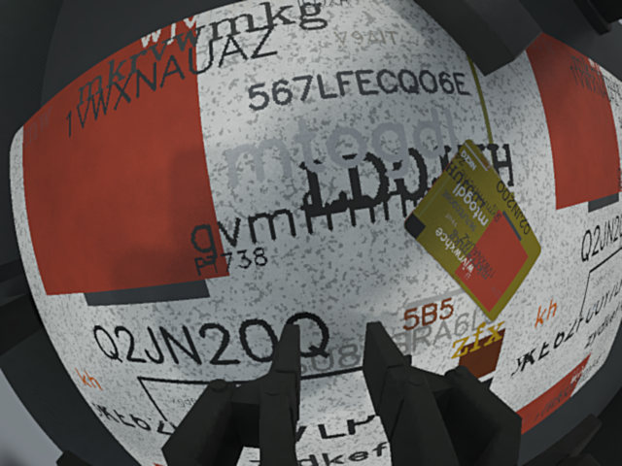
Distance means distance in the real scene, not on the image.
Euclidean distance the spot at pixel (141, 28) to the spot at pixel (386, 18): 125 millimetres.
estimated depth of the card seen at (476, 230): 99 millimetres.
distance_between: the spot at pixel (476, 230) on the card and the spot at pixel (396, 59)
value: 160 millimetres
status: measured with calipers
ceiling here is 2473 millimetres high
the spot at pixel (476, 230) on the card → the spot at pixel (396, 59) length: 160 millimetres.
